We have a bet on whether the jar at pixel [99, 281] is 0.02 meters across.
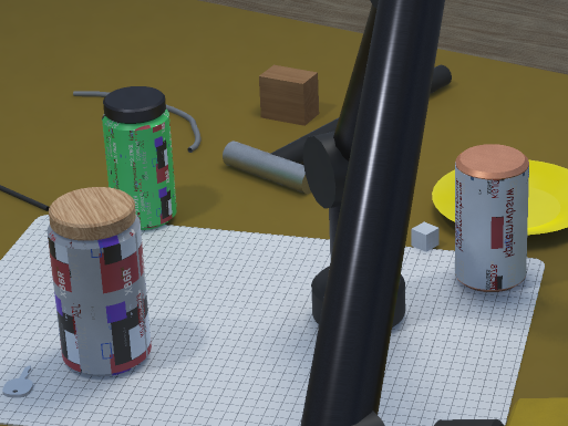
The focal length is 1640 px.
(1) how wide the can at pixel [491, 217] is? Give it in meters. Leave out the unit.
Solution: 0.06
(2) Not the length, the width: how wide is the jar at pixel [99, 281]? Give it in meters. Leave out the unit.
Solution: 0.07
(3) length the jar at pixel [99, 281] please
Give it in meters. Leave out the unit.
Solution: 0.16
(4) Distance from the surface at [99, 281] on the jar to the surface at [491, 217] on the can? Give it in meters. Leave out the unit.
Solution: 0.35
